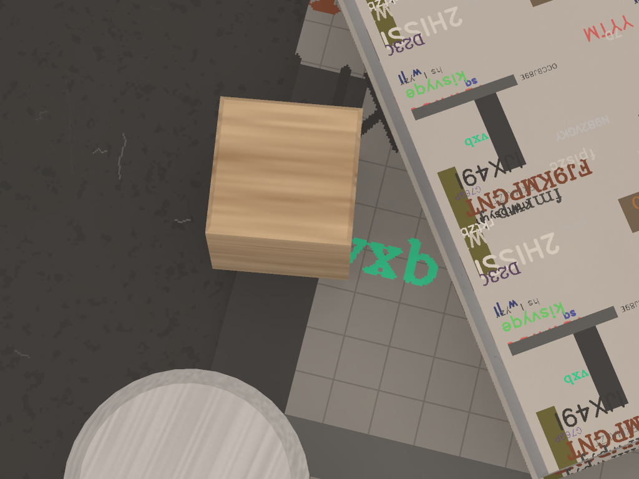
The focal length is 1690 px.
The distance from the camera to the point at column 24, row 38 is 532 mm.
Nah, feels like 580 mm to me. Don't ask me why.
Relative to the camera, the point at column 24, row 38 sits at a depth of 532 mm.
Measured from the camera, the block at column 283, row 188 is 474 mm away.
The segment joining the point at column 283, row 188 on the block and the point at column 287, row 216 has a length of 8 mm.
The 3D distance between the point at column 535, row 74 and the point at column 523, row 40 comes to 11 mm.
